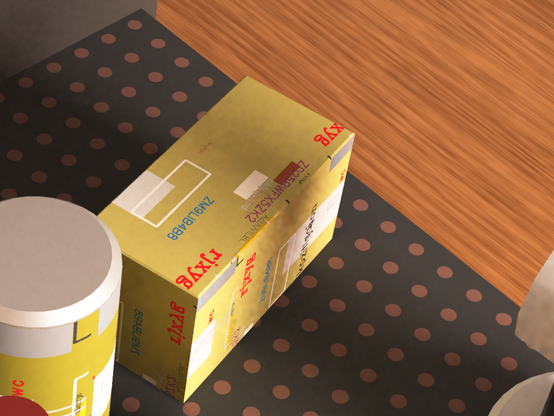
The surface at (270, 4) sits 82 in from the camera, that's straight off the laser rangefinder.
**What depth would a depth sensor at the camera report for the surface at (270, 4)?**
82 in.

